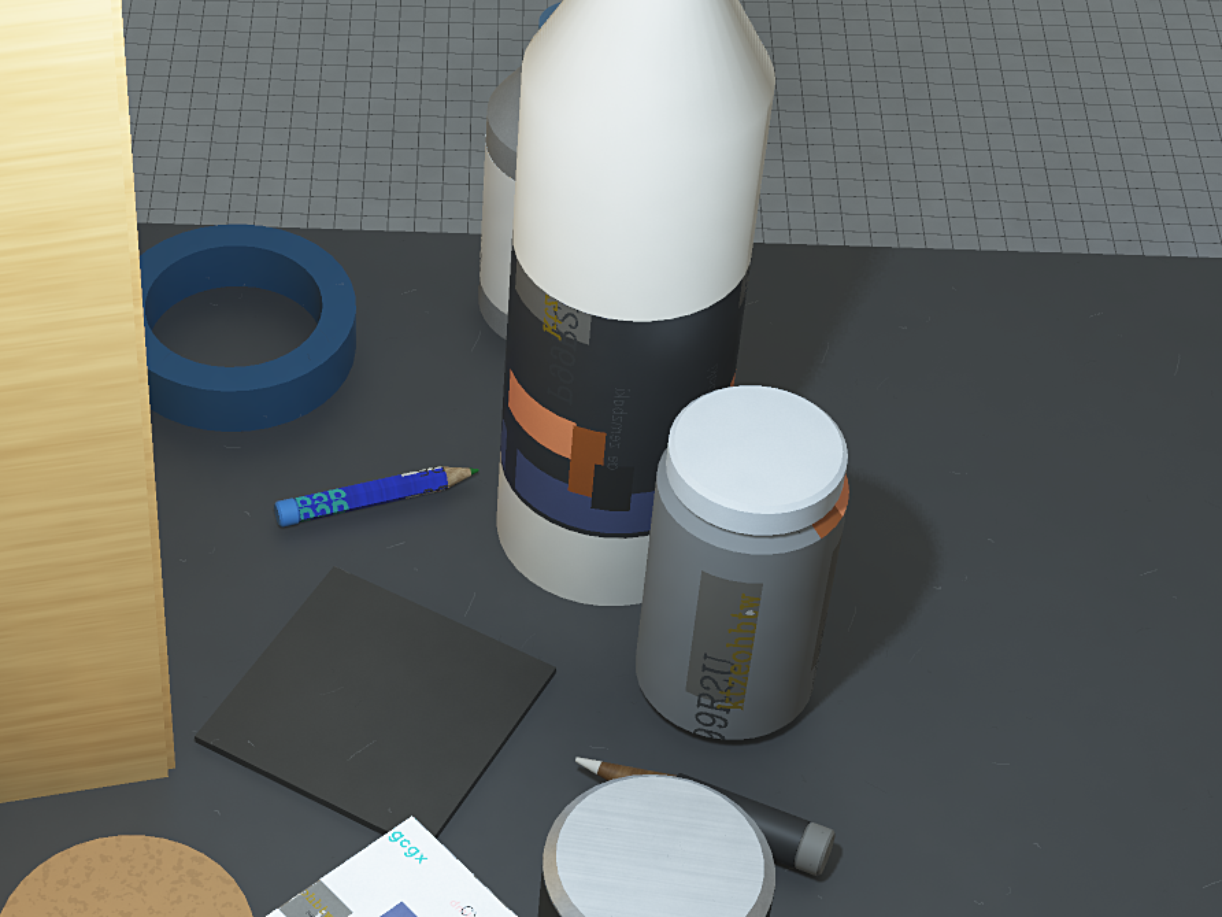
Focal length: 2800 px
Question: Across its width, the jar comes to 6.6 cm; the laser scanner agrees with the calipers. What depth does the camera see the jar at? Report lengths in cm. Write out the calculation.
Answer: Physical span ≈ 6.6 cm, as given
Edge pixels: (648, 551), (833, 574)
Span in the image = sqrt((833 - 648)^2 + (574 - 551)^2) = 186 px
Depth = focal length * physical span / span in the image = 2800 * 6.6 / 186 = 99.4 cm
